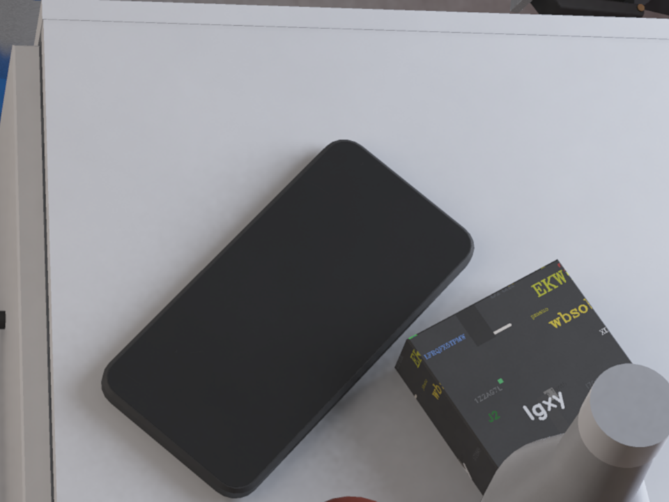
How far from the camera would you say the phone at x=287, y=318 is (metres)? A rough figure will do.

1.3

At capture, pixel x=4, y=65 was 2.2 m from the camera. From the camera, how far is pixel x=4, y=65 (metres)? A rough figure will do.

2.2

